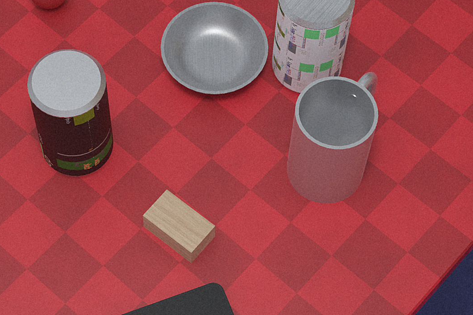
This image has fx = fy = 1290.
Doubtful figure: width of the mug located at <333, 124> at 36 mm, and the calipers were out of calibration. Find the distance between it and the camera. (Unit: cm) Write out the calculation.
Real size ≈ 6.7 cm
Opposite edges: (292, 129), (371, 141)
Size in pixels = √((371 − 292)² + (141 − 129)²) = 80 px
Distance = focal length × real size / size in pixels = 1290 × 6.7 / 80 = 108.0 cm
